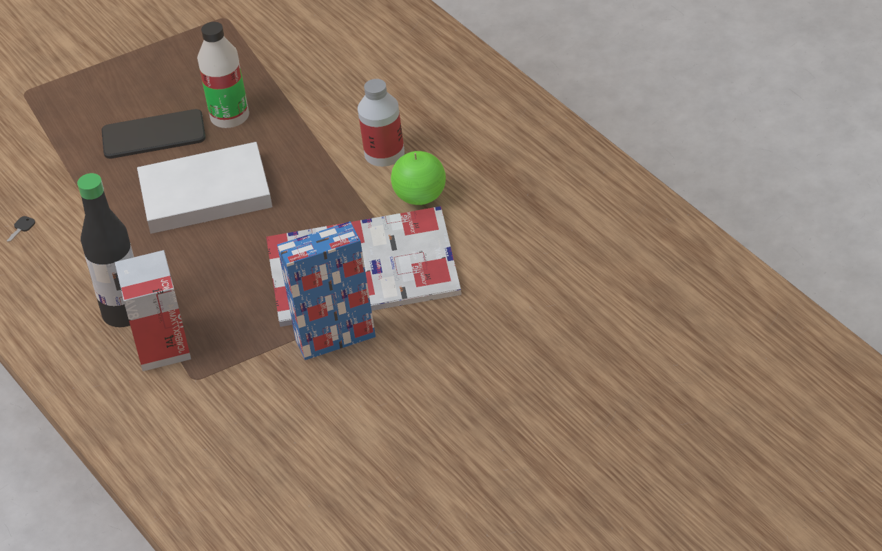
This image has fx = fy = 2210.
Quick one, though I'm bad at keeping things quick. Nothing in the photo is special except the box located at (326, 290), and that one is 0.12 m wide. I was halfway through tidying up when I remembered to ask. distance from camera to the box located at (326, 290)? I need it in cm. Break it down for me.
True span = 12.0 cm (from the question)
Edge pixels: (287, 298), (366, 283)
Span in the image = √((366 - 287)² + (298 - 283)²) = 80 px
Depth = focal length × true span / span in the image = 2210 × 12.0 / 80 = 331.5 cm
